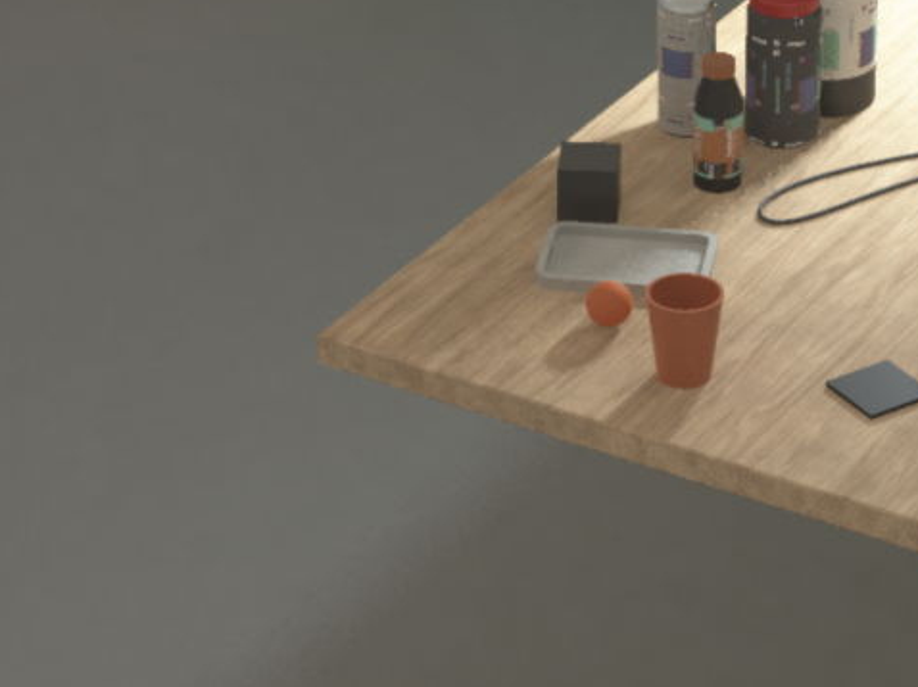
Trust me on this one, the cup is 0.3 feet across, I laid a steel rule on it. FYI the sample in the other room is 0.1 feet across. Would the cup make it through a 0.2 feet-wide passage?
no
